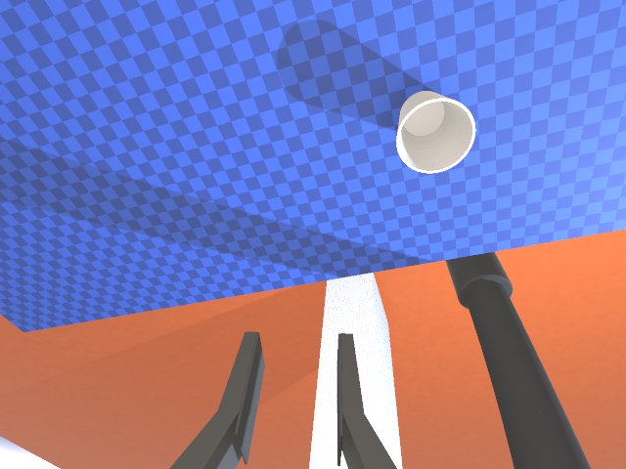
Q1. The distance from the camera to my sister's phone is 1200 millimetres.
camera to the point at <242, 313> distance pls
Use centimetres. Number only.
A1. 213.9

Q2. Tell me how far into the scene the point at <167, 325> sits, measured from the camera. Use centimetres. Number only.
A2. 228.8

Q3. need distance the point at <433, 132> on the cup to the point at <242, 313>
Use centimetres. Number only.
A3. 191.8

